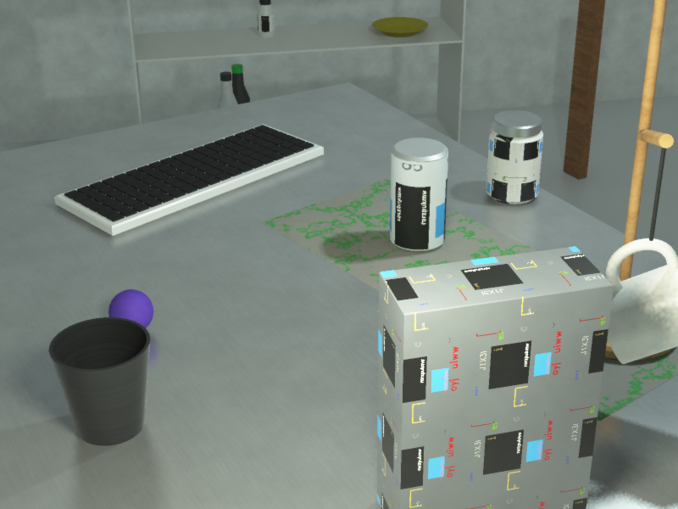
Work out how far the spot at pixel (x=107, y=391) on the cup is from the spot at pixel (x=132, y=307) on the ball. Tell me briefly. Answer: Around 0.187 meters, point to point.
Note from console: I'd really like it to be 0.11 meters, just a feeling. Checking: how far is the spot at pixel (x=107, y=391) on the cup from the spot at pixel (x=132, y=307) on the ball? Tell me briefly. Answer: About 0.187 meters.
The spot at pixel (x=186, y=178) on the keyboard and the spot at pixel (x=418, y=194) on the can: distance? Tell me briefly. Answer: 0.353 meters or so.
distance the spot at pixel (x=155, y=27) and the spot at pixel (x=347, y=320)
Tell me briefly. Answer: Looks like 2.812 meters.
